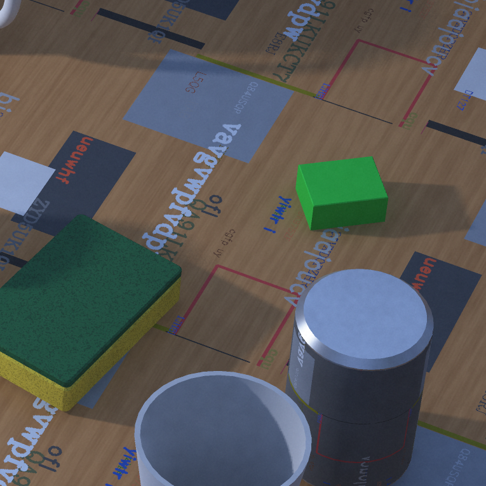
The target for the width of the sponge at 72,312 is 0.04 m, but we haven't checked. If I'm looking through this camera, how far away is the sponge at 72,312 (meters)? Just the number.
1.85
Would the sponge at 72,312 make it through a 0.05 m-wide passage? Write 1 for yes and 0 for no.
0
